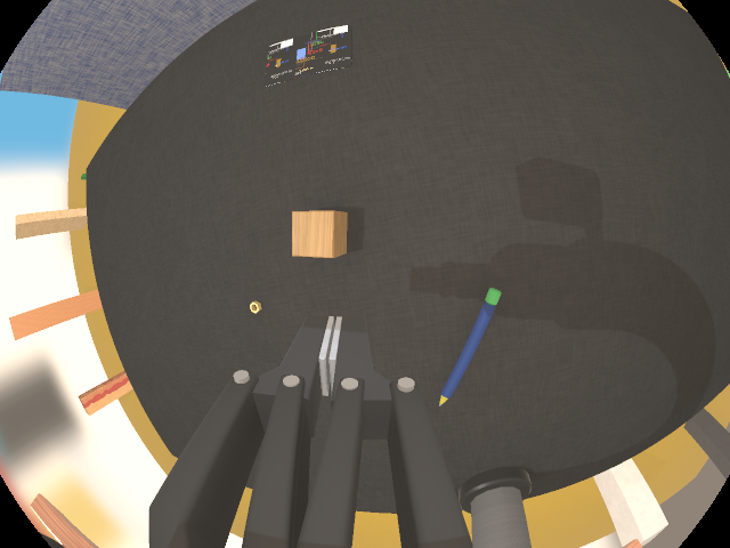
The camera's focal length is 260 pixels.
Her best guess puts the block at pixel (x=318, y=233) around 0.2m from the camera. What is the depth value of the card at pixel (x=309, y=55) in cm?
~16.9cm.
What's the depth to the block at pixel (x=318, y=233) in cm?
~16.6cm.
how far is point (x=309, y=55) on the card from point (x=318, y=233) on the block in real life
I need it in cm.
~16.9cm.
